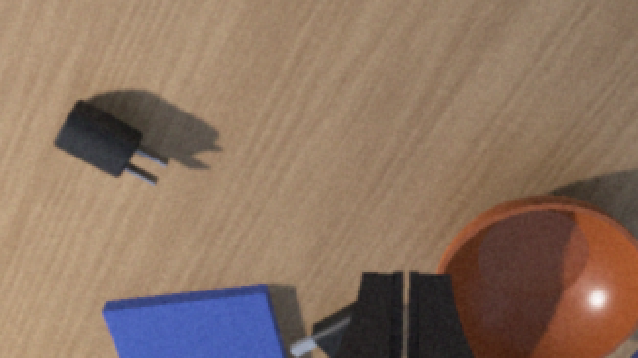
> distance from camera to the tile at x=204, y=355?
It's roughly 54 centimeters from the lens.
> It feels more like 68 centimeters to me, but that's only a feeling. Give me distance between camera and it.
It's roughly 54 centimeters from the lens.
